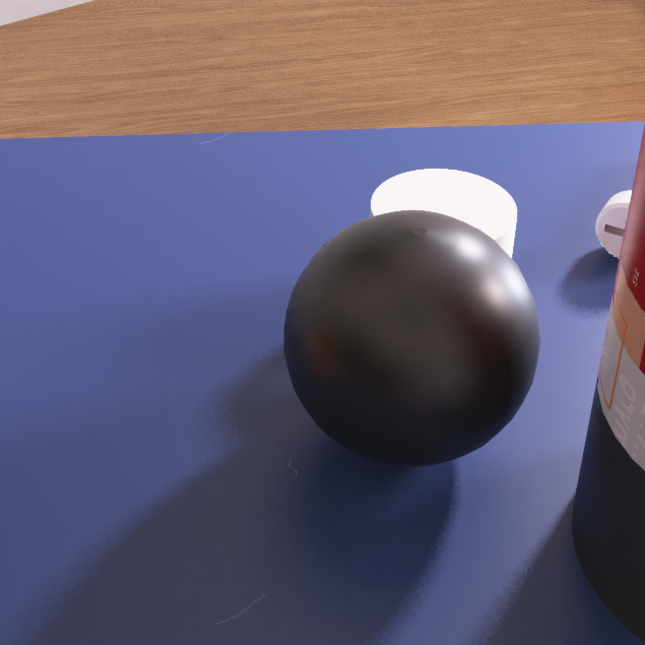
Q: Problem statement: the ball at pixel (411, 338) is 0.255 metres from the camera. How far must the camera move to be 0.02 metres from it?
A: 0.235 metres.
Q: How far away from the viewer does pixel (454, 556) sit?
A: About 0.271 metres.
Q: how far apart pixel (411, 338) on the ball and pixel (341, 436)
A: About 0.03 metres.
